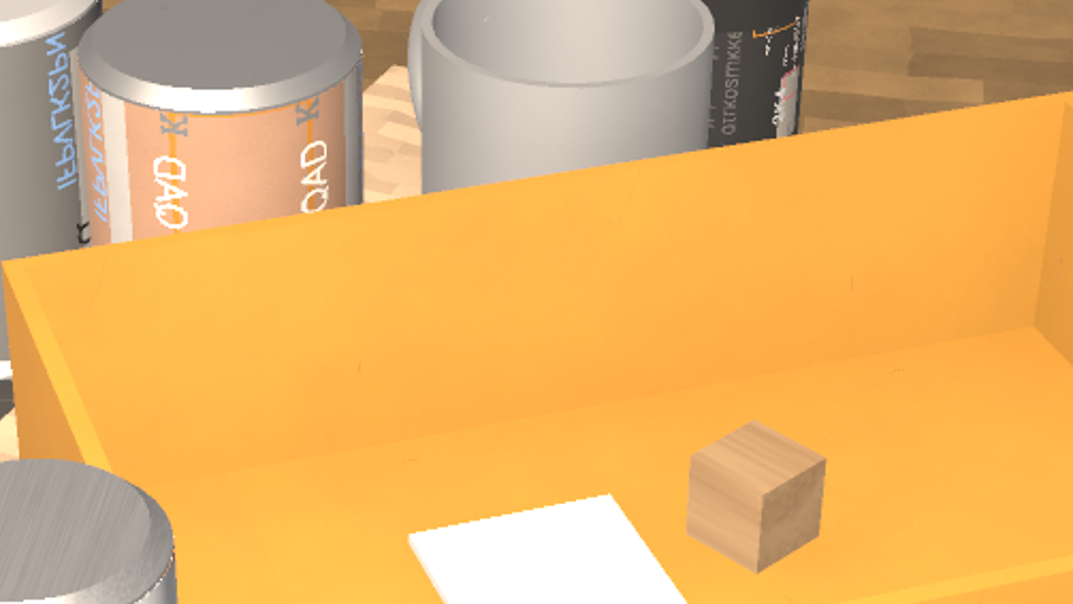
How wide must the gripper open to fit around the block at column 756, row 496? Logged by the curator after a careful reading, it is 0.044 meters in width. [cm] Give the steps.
Physical size = 4.4 cm (given)
So the width is 4.4 cm.
